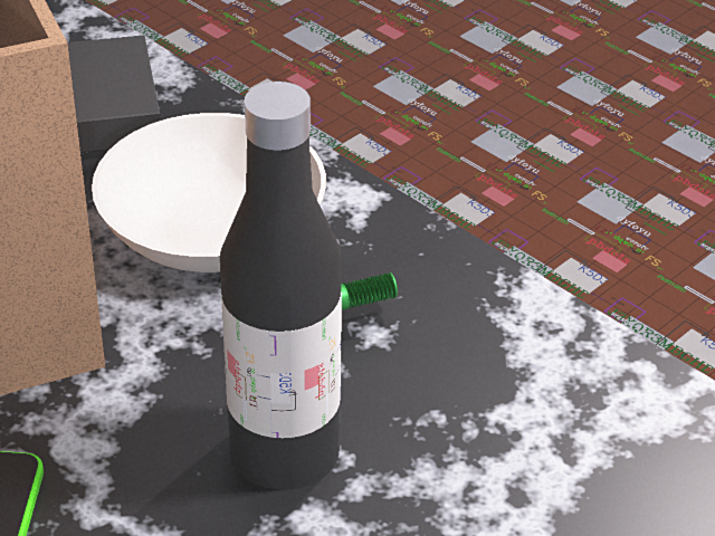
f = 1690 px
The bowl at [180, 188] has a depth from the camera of 108 cm.
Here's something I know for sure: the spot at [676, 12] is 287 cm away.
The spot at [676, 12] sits 287 cm from the camera.
